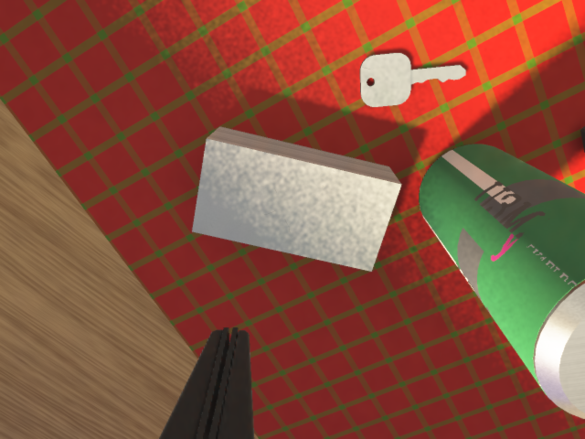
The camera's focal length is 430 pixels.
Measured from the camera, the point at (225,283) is 10.1 inches away.
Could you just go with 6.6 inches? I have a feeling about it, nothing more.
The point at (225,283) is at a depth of 10.1 inches.
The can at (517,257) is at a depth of 5 inches.
